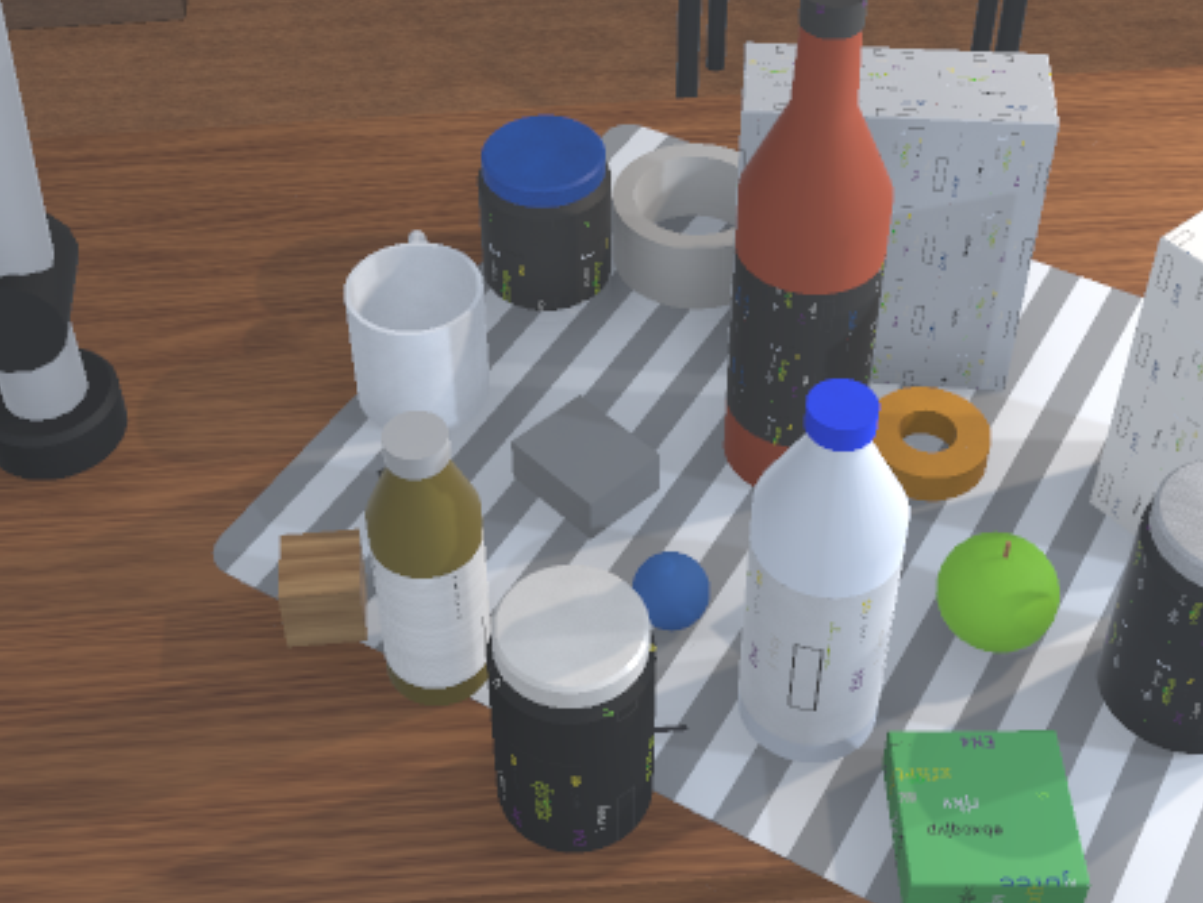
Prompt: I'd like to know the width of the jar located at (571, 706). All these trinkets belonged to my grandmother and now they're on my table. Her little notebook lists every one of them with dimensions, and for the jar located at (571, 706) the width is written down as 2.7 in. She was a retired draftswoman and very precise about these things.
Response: 2.7 in.

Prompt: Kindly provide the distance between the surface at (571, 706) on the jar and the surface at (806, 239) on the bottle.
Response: About 9.9 in.

